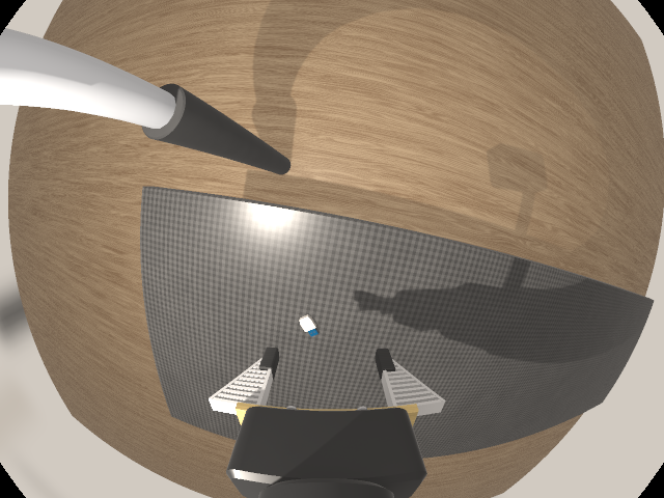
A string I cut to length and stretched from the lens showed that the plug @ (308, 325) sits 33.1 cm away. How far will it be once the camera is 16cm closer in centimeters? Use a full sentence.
That comes to 17.1cm.
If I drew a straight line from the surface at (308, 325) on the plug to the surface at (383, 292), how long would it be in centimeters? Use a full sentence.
A straight line from the surface at (308, 325) on the plug to the surface at (383, 292) would be 11.3cm long.
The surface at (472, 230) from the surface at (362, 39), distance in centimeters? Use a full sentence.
In the real scene, the surface at (472, 230) and the surface at (362, 39) are separated by 114.8cm, point to point.
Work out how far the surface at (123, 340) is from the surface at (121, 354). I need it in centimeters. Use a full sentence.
A straight line from the surface at (123, 340) to the surface at (121, 354) would be 20.2cm long.
